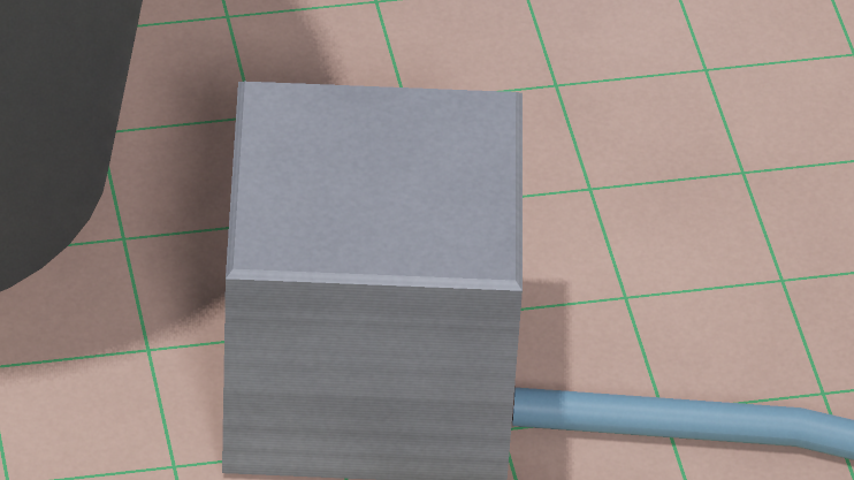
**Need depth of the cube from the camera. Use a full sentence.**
The depth of the cube is 522mm.

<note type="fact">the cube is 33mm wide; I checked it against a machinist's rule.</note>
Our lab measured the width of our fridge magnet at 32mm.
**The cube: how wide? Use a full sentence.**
The span of the cube from edge to edge is 33mm.

